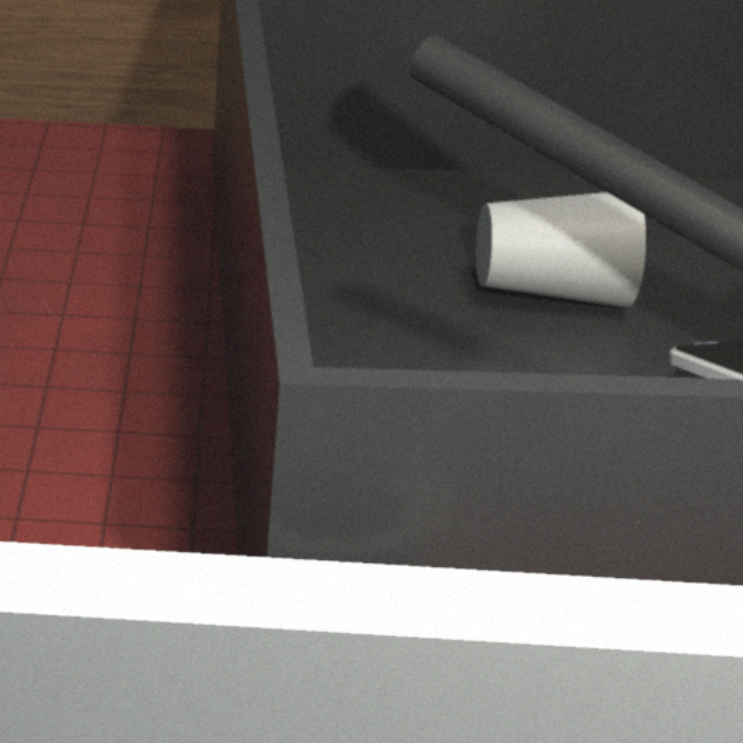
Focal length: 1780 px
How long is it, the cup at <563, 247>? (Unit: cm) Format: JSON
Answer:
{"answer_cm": 9.2}
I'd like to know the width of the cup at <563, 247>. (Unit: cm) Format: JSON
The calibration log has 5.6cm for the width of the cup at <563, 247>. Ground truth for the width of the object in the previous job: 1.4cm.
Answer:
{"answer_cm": 5.6}
